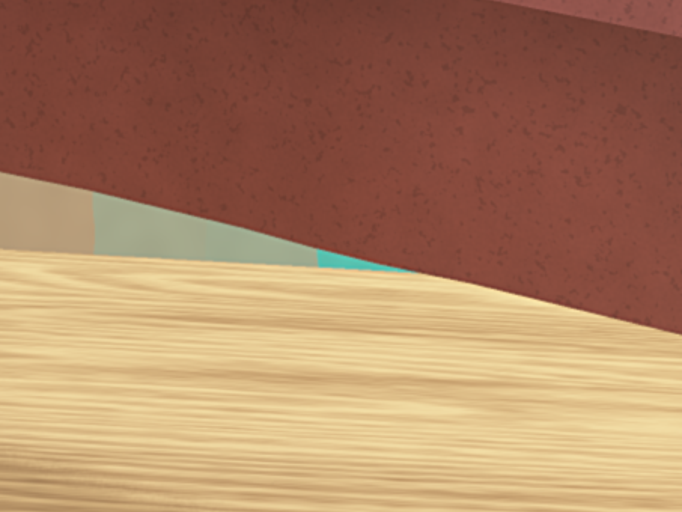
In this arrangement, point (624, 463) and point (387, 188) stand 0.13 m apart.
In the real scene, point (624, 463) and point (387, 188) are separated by 0.13 m, point to point.
